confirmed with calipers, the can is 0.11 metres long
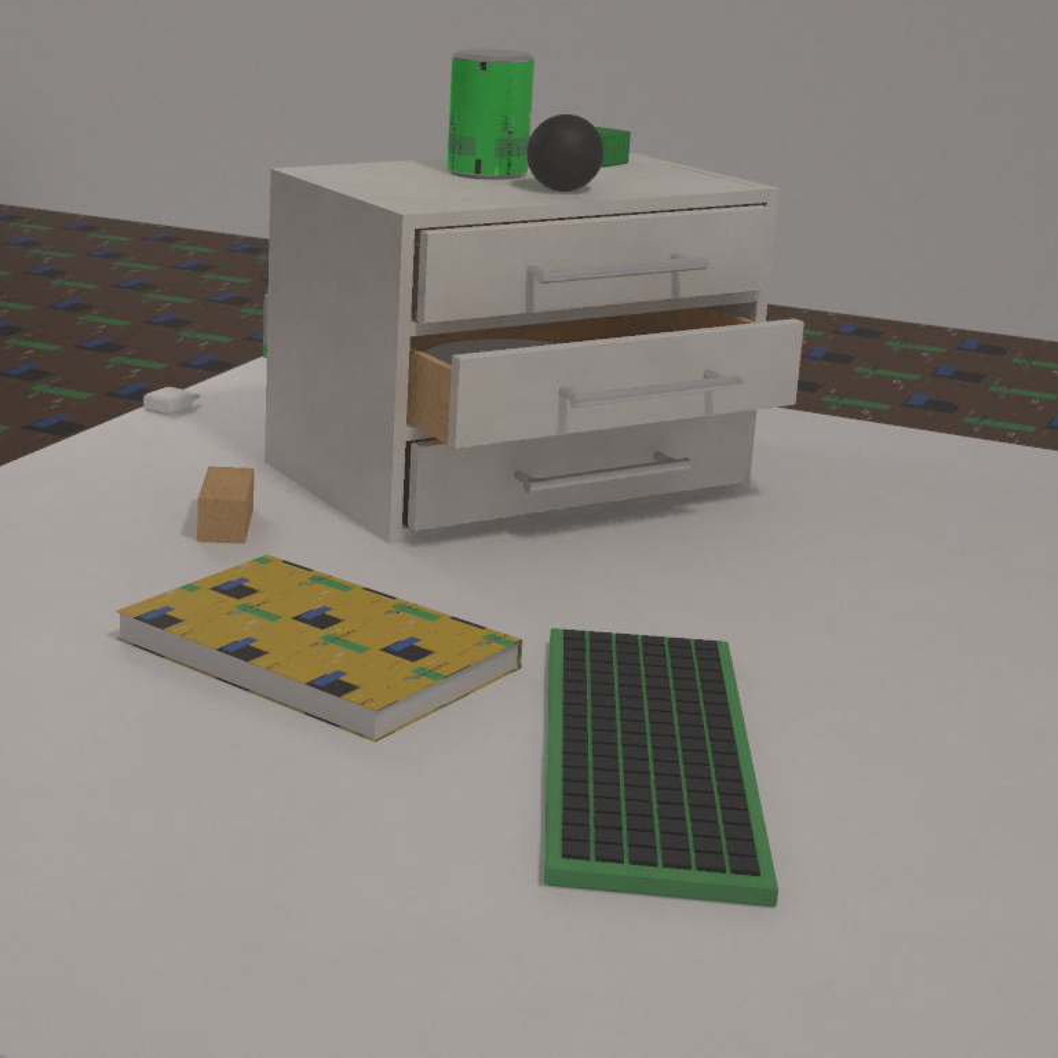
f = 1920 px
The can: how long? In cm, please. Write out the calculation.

Actual size = 11.0 cm (as stated)
So the length is 11.0 cm.
